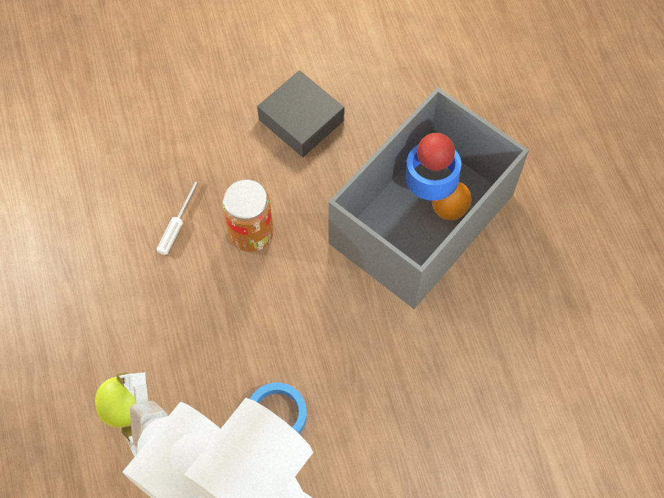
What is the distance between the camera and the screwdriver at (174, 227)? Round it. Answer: Approx. 1.9m.
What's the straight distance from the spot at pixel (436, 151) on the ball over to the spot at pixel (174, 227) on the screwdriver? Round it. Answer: Approx. 0.5m.
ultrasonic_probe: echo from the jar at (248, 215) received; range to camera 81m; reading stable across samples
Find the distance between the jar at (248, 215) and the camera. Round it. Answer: About 1.7m, going by the photo. Is 81m a typo?
